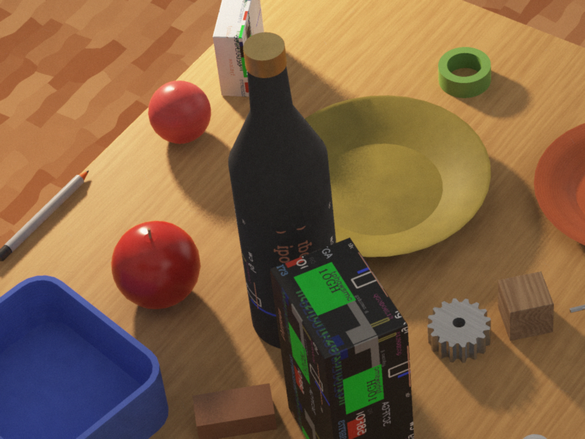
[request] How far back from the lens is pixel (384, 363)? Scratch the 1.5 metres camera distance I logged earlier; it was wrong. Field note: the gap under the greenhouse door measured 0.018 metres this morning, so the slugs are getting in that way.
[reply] Approx. 1.36 metres.
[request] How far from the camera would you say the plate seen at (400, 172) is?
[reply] Approx. 1.67 metres.
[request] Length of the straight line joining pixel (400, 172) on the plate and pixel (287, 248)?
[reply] Approx. 0.24 metres.
